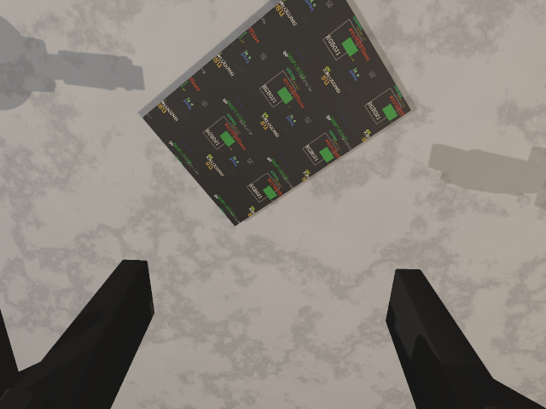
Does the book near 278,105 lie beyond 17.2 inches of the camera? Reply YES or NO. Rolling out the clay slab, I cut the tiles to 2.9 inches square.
NO
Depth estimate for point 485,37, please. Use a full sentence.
The distance from the camera to point 485,37 is 12.9 inches.
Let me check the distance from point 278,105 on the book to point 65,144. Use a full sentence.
A straight line from point 278,105 on the book to point 65,144 would be 8.9 inches long.
